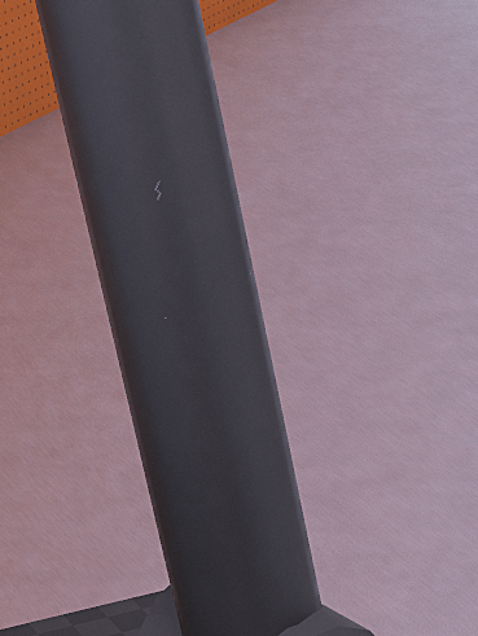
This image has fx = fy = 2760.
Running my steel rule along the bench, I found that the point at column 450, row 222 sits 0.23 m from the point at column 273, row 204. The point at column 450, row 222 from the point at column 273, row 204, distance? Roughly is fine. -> 0.23 m
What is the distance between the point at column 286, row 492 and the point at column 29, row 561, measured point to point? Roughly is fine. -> 1.81 m
